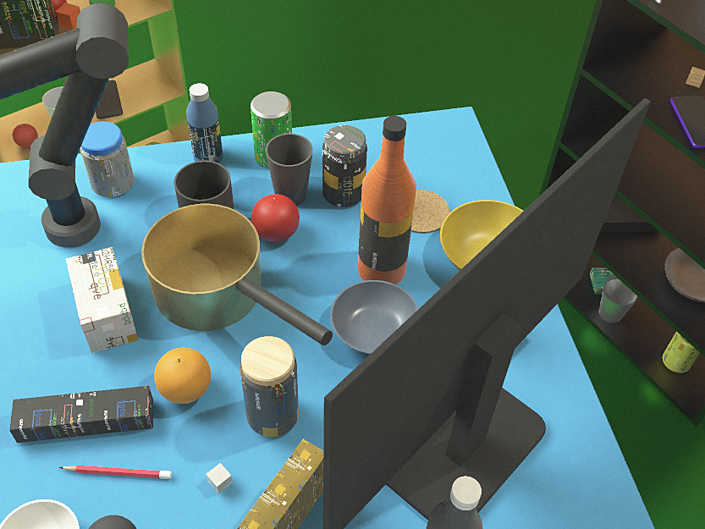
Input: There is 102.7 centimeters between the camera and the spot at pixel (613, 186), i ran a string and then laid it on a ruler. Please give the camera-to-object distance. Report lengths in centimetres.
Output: 102.7 centimeters.
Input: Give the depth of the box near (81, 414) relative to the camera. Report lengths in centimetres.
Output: 113.2 centimeters.
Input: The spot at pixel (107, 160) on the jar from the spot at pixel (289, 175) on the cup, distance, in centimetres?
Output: 29 centimeters.
